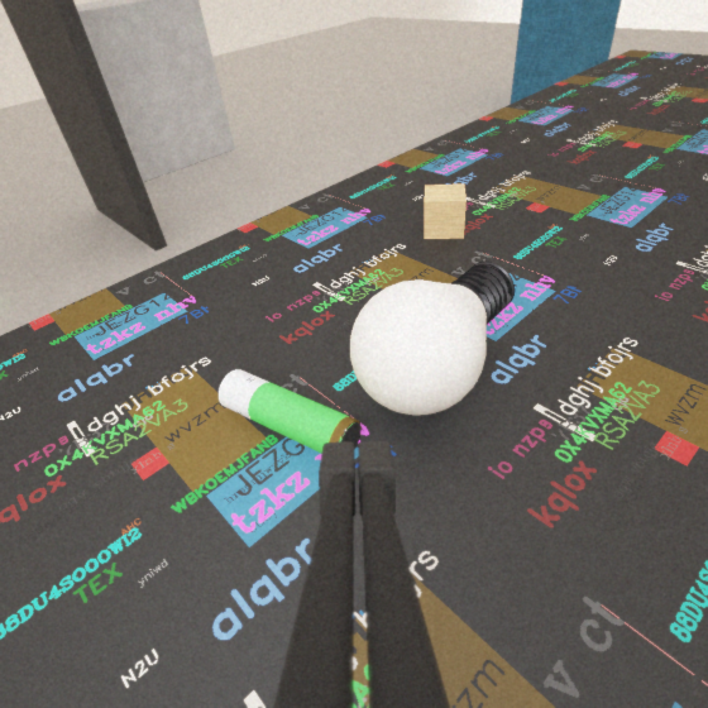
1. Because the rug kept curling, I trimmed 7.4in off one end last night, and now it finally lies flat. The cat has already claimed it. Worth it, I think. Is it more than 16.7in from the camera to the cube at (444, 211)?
No
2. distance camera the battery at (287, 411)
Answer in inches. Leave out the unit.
7.8
